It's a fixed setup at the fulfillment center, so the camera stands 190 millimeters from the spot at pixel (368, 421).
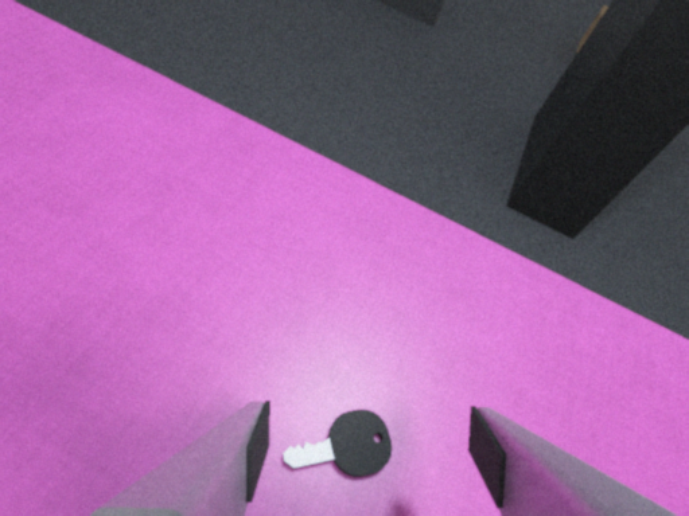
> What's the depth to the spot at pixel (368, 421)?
190 millimeters
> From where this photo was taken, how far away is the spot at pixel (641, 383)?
238 millimeters
